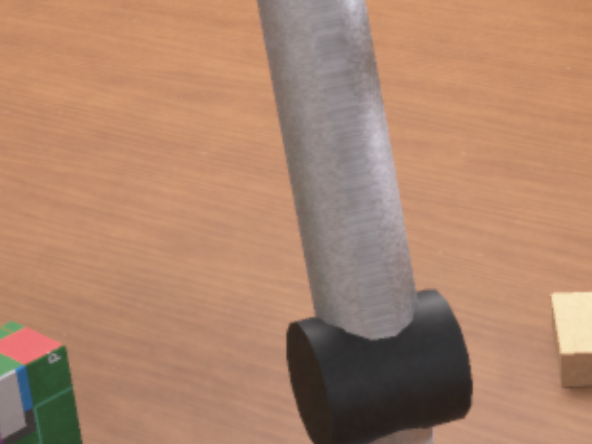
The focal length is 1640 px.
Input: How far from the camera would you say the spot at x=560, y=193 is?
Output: 121 cm
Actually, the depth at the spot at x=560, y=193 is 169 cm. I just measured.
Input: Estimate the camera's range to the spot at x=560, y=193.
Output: 169 cm
